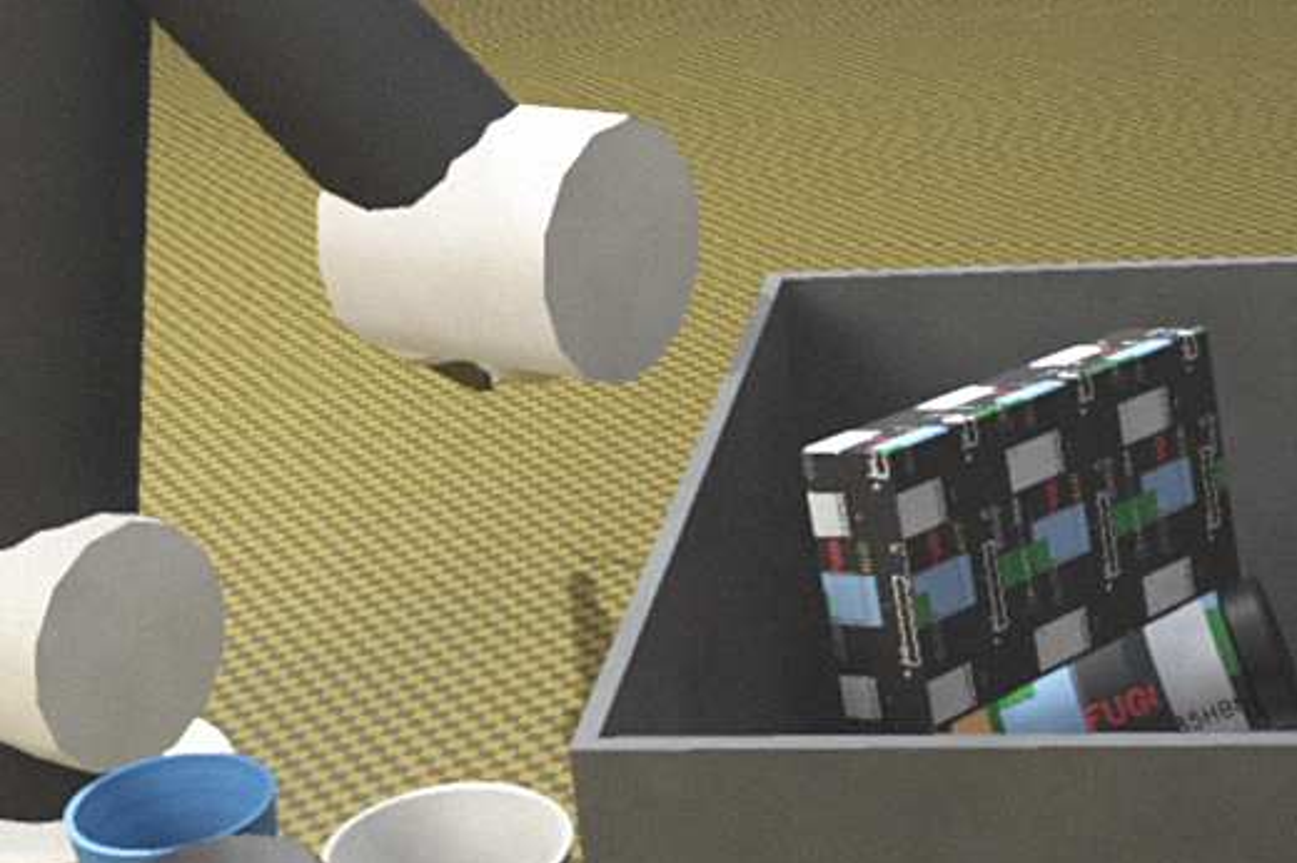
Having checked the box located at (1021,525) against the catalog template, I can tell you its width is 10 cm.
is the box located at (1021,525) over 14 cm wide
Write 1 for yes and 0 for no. 0
